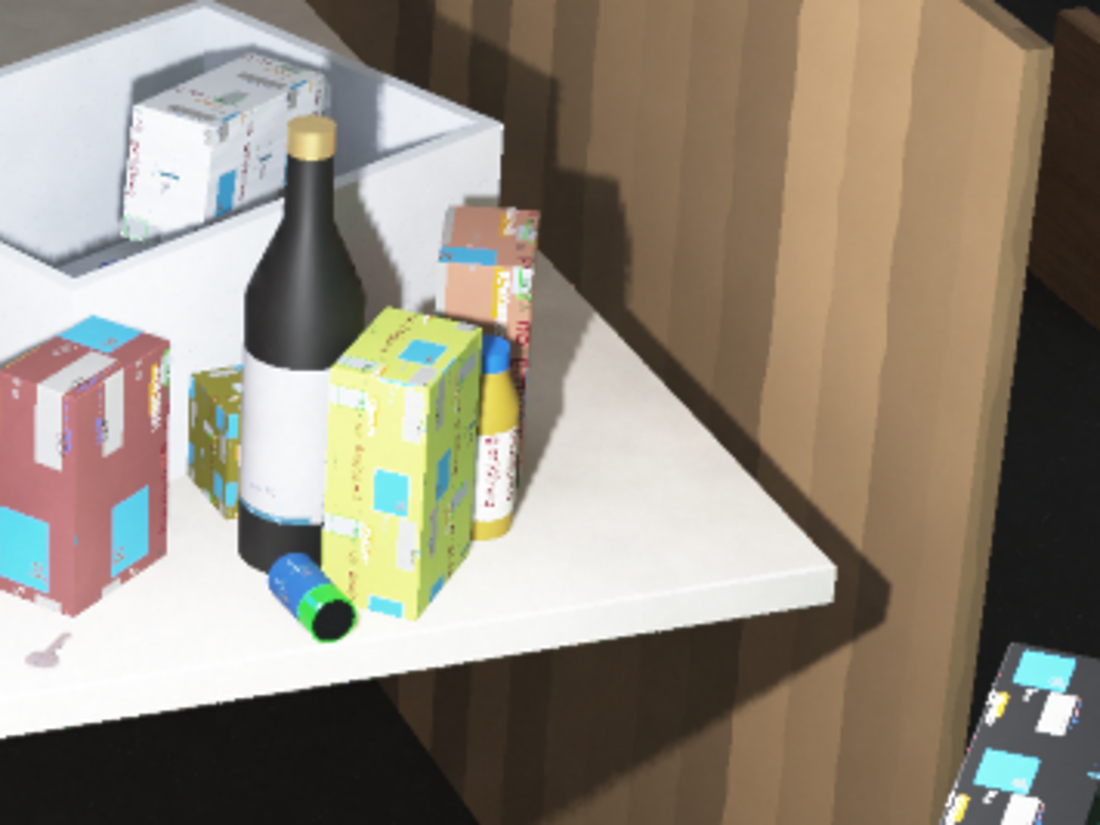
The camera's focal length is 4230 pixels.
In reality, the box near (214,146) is 0.3 feet wide.
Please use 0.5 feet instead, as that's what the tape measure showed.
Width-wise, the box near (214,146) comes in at 0.5 feet.
